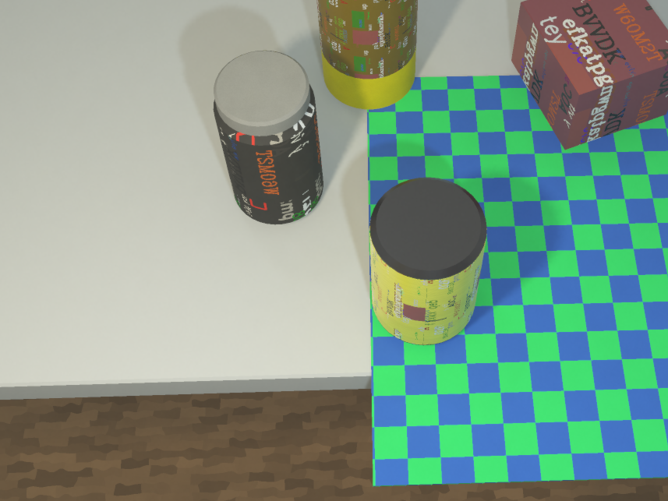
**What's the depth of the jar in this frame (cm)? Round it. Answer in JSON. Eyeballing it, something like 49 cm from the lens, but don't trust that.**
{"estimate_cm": 67}

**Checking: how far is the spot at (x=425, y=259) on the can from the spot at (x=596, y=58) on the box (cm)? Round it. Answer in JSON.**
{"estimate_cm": 23}

